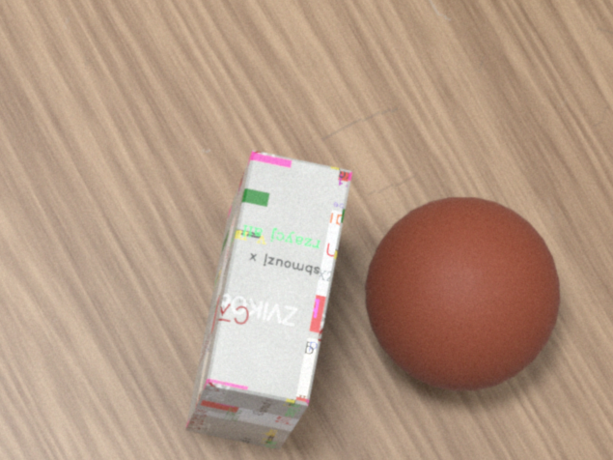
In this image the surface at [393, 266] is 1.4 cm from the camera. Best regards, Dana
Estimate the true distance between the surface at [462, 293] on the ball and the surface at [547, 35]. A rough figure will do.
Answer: 11 cm
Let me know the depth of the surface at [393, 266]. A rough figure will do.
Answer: It looks closer to 98 cm, so I'd double-check that 1.4 cm.
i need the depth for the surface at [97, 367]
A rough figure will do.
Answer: 101 cm
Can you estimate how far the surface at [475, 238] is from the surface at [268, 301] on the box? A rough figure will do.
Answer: 7 cm
